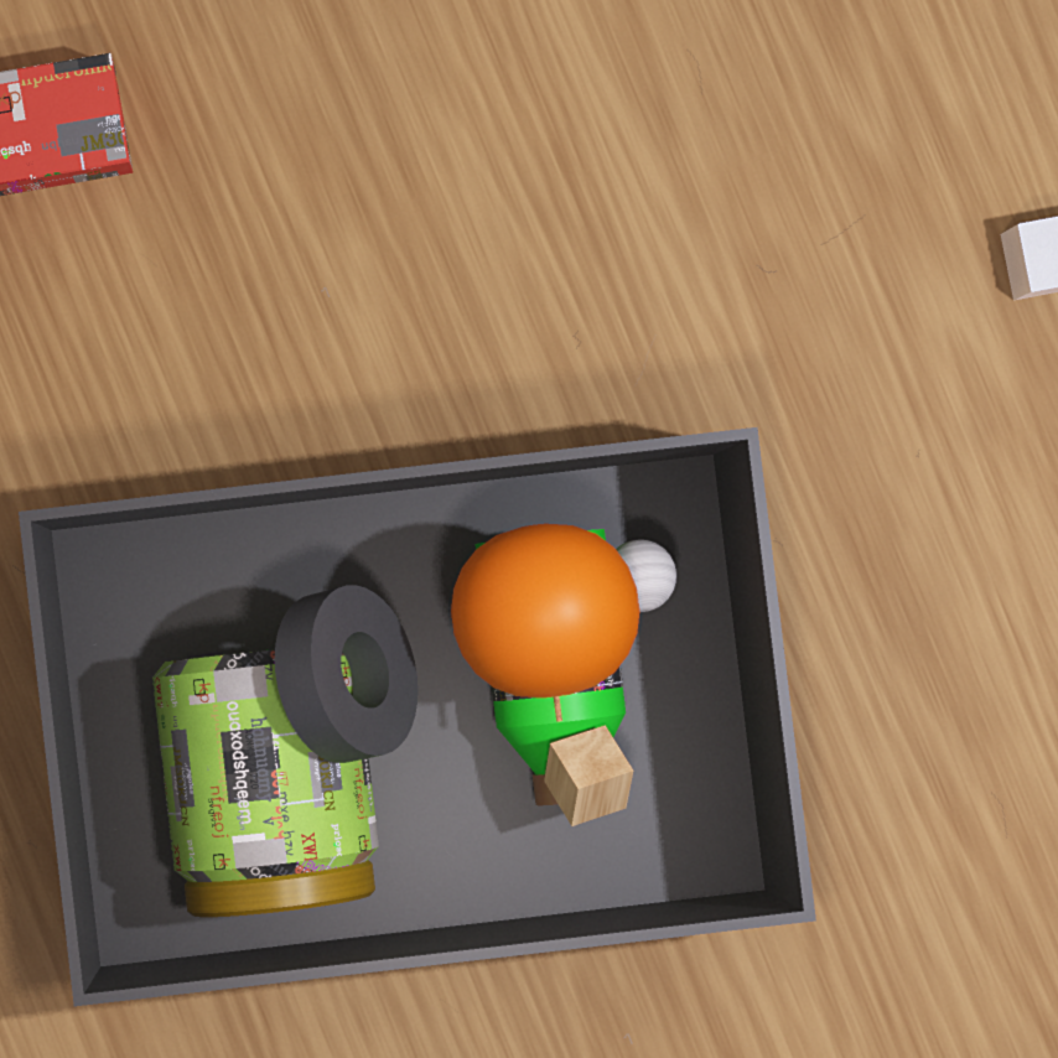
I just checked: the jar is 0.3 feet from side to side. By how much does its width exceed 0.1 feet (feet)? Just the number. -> 0.2
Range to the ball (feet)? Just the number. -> 5.1
